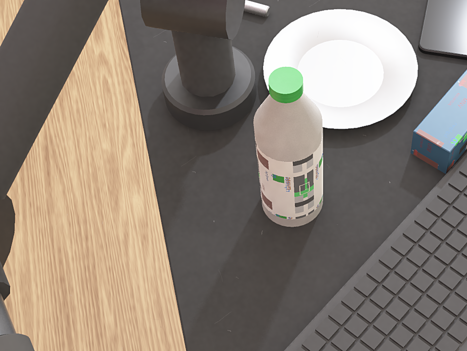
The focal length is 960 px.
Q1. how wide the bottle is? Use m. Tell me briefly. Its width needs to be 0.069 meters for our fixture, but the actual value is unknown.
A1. Edge to edge, the bottle spans 0.061 meters.

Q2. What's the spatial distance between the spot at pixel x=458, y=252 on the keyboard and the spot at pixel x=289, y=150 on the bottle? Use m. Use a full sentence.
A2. The Euclidean distance from the spot at pixel x=458, y=252 on the keyboard to the spot at pixel x=289, y=150 on the bottle measures 0.203 meters.

